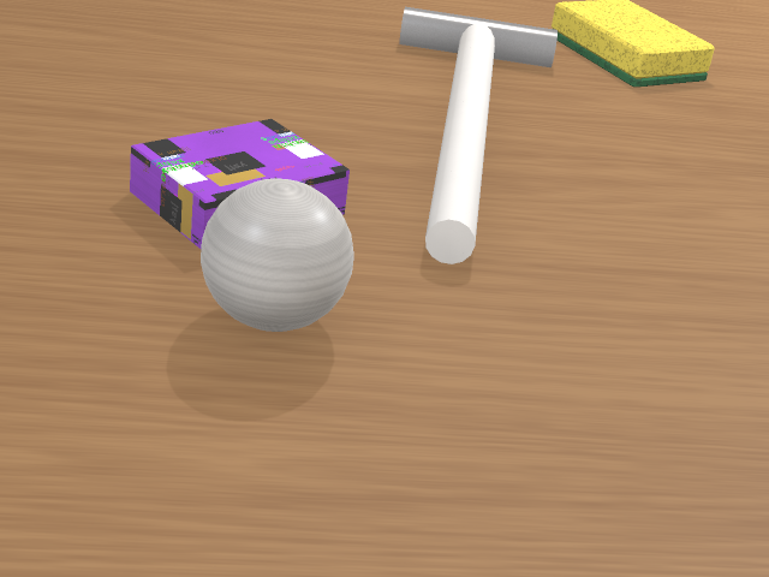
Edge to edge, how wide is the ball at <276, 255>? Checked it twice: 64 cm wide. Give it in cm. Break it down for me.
64 cm can't be right, so I'll go by the picture.
Distance from the camera ≈ 53.8 cm
Opposite edges: (201, 255), (352, 255)
Span in pixels = 352 - 201 = 151 px
Focal length ≈ 1260 px
Actual span = distance from the camera · span in pixels / focal length = 53.8 · 151 / 1260 = 6.4 cm
